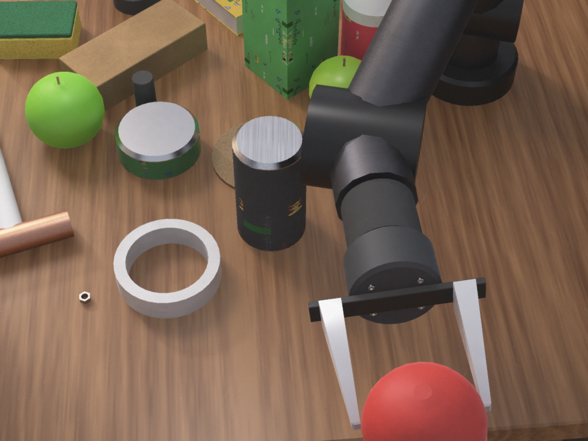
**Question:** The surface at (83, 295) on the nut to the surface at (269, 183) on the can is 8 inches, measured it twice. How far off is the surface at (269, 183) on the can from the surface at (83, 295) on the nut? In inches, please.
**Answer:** 8 inches

